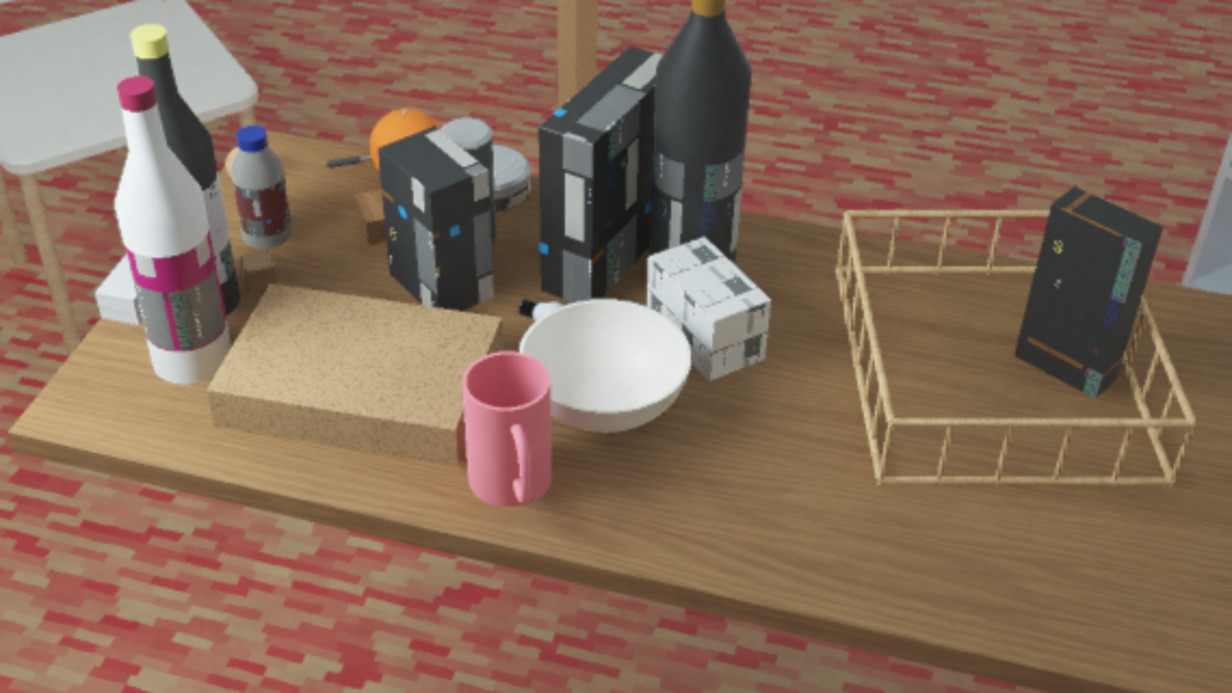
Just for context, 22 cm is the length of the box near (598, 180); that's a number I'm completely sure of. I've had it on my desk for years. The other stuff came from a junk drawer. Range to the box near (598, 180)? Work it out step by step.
Actual size = 22.0 cm (from the question)
Endpoints: (586, 300), (602, 69)
Size in pixels = √((602 - 586)² + (300 - 69)²) = 232 px
Focal length ≈ 1580 px
Depth = focal length × actual size / size in pixels = 1580 × 22.0 / 232 = 149.8 cm
